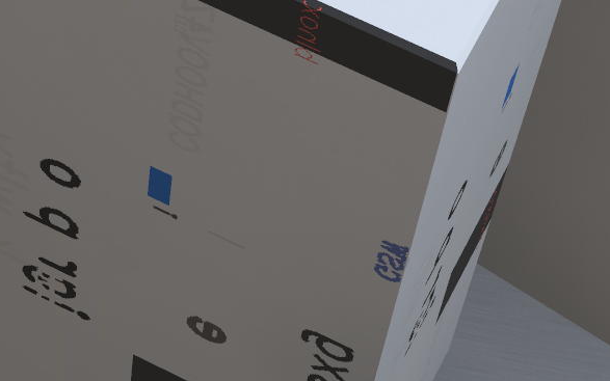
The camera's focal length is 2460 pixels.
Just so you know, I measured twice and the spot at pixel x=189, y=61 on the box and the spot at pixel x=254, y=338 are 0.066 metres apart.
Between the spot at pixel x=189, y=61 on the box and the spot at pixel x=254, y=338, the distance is 0.066 metres.
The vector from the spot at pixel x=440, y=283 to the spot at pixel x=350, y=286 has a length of 0.054 metres.
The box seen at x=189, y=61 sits 0.323 metres from the camera.
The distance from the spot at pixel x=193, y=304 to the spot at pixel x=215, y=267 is 0.014 metres.
